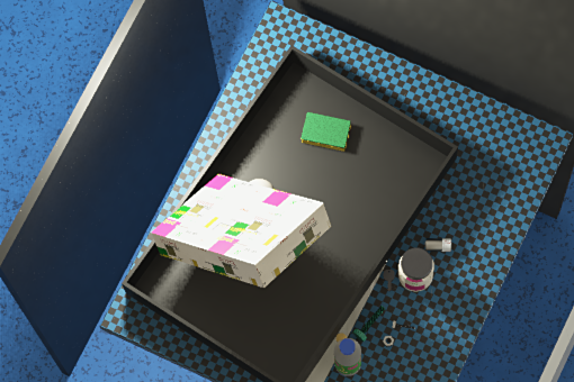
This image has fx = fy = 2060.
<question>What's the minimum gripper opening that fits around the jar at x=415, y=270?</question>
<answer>0.06 meters</answer>
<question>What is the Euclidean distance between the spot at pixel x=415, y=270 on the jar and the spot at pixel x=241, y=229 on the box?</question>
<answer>0.36 meters</answer>
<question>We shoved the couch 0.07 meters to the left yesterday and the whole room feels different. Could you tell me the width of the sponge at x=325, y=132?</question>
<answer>0.06 meters</answer>
